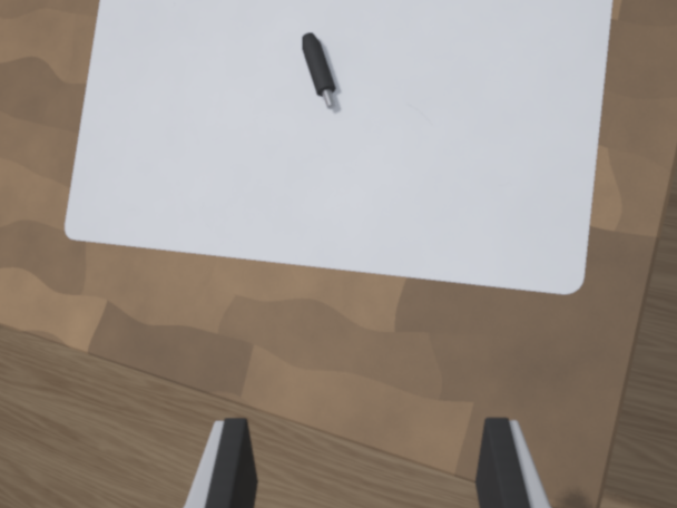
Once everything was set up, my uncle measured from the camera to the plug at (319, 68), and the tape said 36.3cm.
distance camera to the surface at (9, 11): 46.6cm
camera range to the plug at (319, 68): 36.3cm
